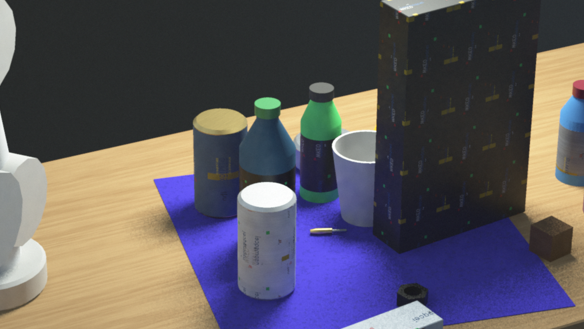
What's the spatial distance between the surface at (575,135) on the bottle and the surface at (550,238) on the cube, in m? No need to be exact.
0.2 m.
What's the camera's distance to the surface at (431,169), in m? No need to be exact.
2.2 m.
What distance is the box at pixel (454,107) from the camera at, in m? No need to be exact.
2.2 m.
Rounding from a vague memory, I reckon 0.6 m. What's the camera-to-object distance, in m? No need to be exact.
2.2 m.
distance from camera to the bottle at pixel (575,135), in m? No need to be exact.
2.4 m.
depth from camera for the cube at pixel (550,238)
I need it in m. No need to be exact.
2.2 m.
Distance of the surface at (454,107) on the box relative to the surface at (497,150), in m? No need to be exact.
0.1 m.
